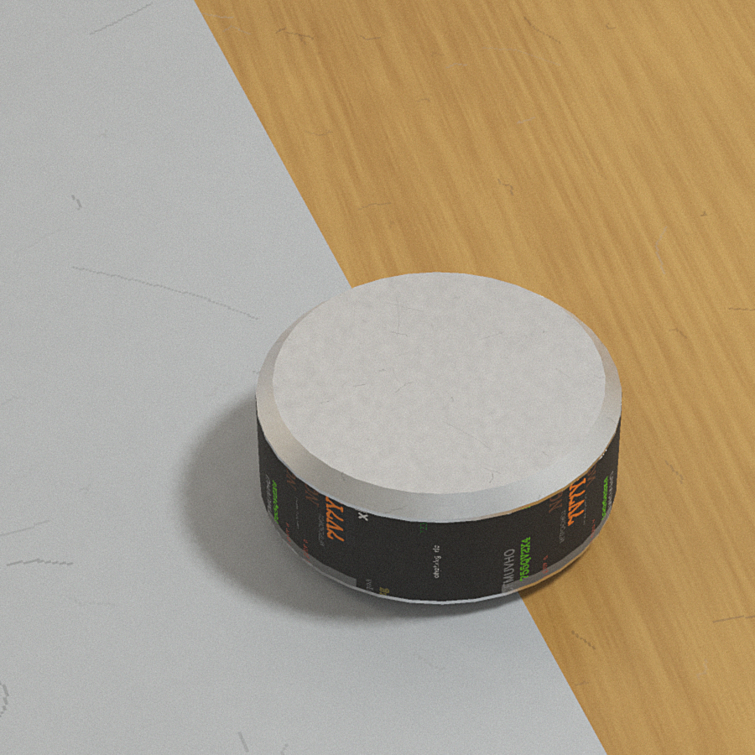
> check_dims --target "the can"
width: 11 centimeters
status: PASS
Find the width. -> 11 centimeters
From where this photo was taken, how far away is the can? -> about 84.7 centimeters
